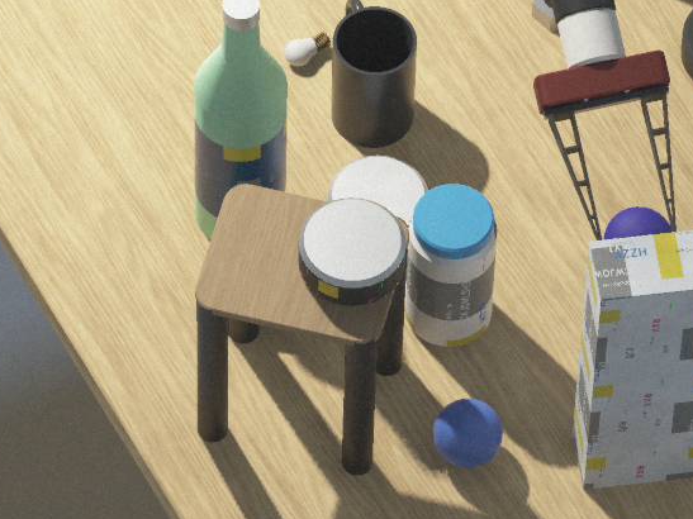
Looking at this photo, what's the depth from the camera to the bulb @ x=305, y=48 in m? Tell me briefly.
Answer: Estimated at 5.44 m.
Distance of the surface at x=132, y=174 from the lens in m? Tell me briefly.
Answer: Depth: 5.39 m.
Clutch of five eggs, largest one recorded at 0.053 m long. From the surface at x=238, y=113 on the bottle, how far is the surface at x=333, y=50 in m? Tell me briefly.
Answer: Around 0.17 m.
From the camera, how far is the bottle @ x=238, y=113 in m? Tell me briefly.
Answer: 5.19 m.
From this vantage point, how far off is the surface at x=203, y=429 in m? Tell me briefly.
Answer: The depth is 5.24 m.
